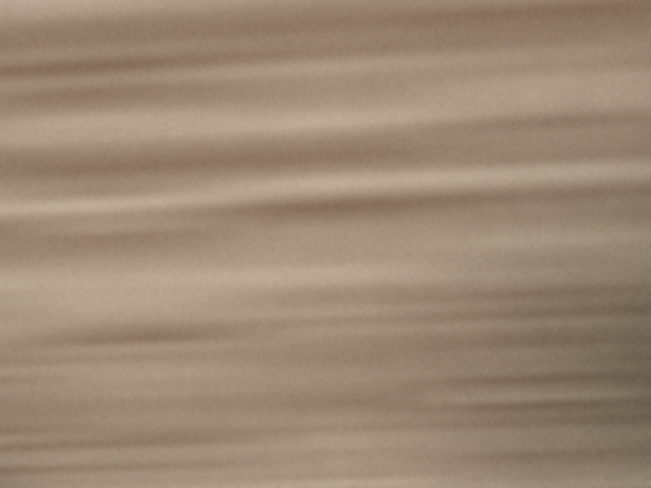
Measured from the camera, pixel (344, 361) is 90 mm away.
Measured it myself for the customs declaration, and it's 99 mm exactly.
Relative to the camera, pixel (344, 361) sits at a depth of 99 mm.
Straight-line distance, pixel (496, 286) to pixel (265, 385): 30 mm.
